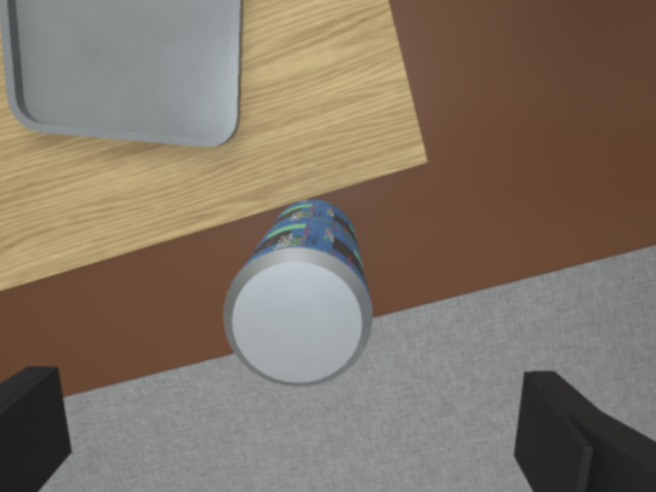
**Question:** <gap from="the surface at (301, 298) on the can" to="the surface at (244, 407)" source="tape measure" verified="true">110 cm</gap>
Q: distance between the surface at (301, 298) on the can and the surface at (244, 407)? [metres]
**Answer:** I get 1.1 m.

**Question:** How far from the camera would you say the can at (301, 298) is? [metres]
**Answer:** The depth is 0.159 m.

